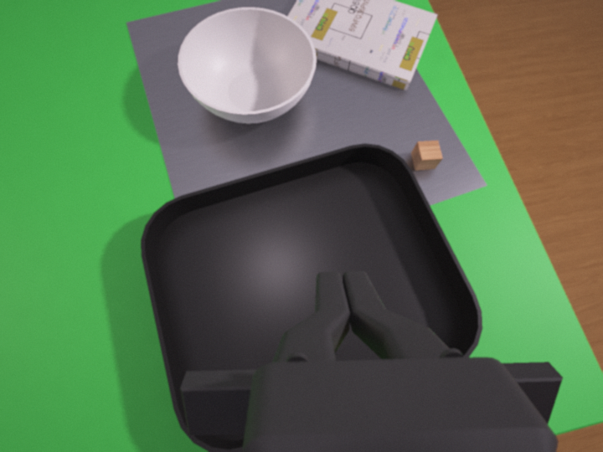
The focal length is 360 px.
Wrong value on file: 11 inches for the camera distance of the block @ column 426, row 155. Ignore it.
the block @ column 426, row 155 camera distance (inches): 15.5
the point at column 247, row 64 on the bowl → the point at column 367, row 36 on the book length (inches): 6.2
